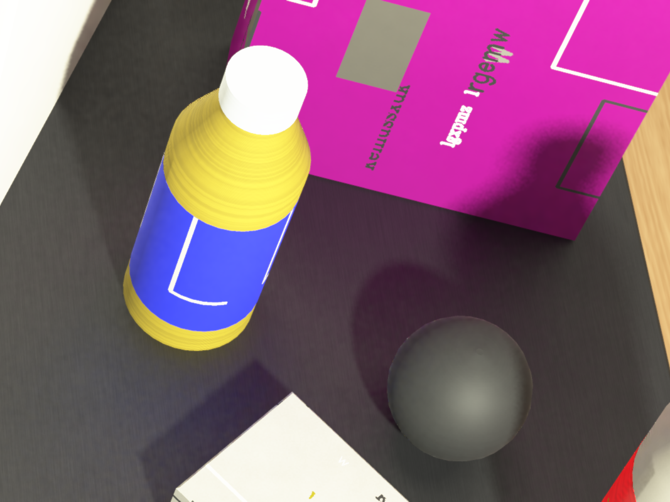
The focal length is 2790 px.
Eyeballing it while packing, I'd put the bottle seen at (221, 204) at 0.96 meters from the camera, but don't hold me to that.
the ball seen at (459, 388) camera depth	1.059 meters.
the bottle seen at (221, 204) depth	1.018 meters.
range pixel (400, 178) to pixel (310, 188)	0.038 meters.
